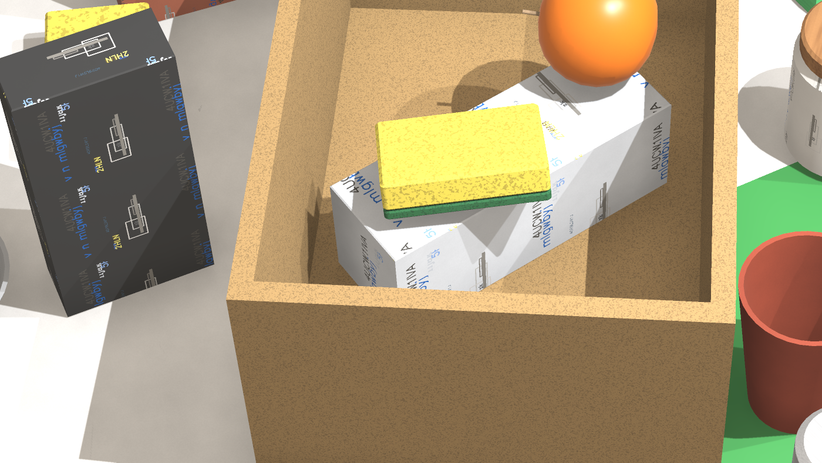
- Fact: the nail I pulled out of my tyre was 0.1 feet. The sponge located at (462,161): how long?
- About 0.3 feet
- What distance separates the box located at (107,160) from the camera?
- About 4.3 feet
